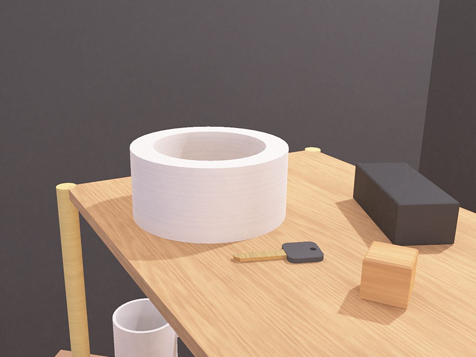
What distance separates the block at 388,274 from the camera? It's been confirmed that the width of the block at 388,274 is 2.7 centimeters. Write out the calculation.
True span = 2.7 cm (your figure)
Endpoints: (361, 269), (414, 279)
Apparent span = sqrt((414 - 361)**2 + (279 - 269)**2) = 54 px
Focal length ~ 560 px
Distance = focal length * true span / apparent span = 560 * 2.7 / 54 = 28.0 cm
